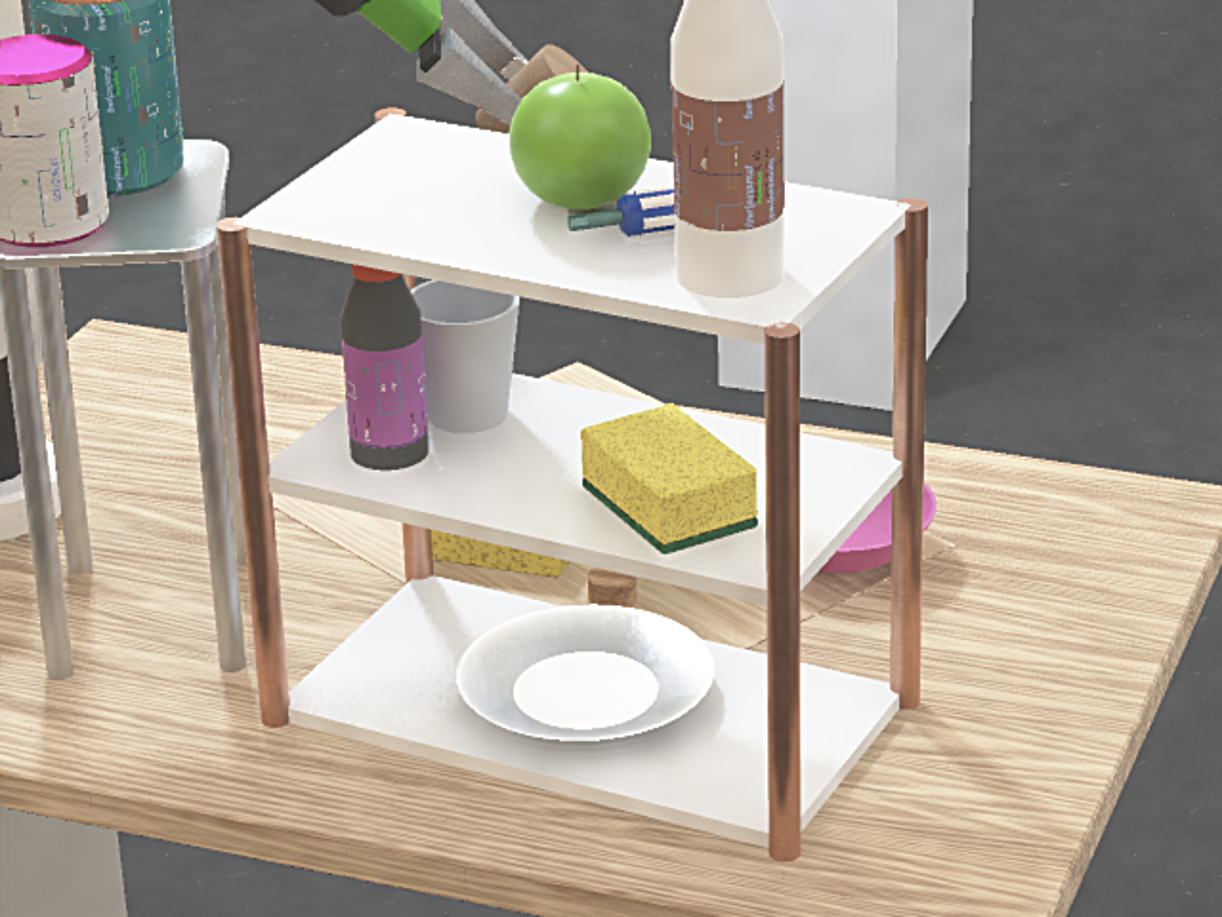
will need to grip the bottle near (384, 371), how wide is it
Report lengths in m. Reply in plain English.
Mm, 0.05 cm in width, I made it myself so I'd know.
Roughly 0.05 meters. The 0.05 cm figure must have the wrong number or unit.
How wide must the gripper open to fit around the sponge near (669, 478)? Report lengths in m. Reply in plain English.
0.07 meters, roughly.
